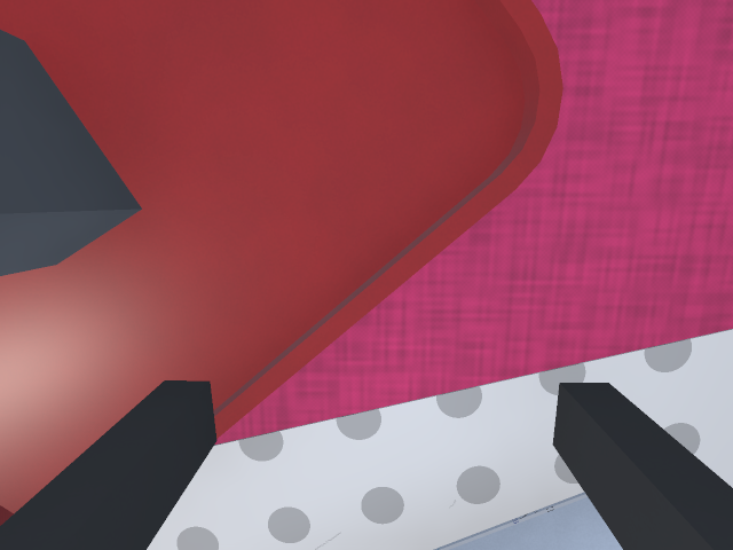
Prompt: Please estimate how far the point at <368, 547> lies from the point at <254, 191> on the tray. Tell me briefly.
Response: Approximately 13.9 centimeters.

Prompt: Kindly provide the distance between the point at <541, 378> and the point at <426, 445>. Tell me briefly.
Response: 4.7 centimeters

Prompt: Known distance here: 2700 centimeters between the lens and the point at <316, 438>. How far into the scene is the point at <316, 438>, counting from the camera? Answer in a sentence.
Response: About 13.8 centimeters, going by the photo. Is 2700 centimeters a typo?

